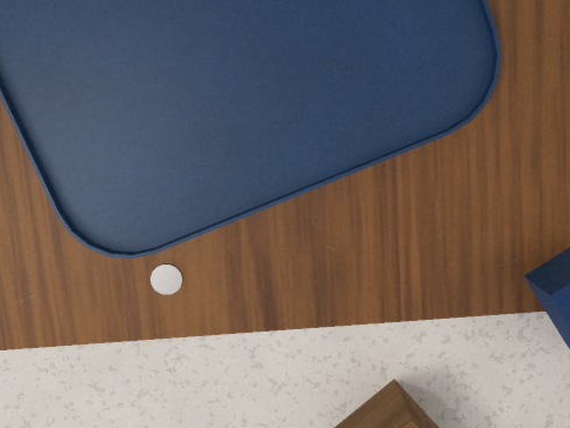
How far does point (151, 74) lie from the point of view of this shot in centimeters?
35.8 cm

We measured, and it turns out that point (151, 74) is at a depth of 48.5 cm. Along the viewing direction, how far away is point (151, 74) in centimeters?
48.5 cm

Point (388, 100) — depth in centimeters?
49.2 cm

